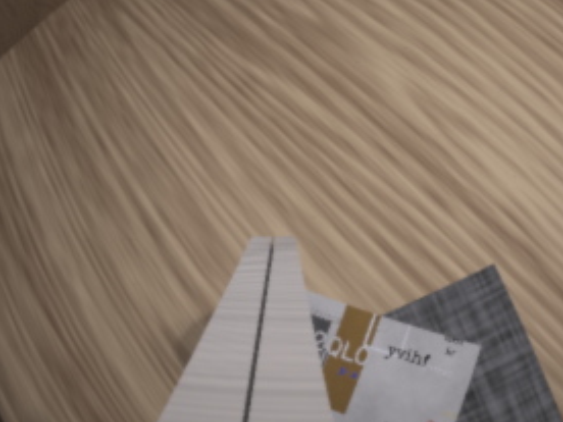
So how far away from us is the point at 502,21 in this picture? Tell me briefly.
Maybe 0.39 m.

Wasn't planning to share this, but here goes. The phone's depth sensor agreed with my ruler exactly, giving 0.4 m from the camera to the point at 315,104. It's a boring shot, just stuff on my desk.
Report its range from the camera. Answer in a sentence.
The answer is 0.4 m.

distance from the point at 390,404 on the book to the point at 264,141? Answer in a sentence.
It comes to 0.255 m.

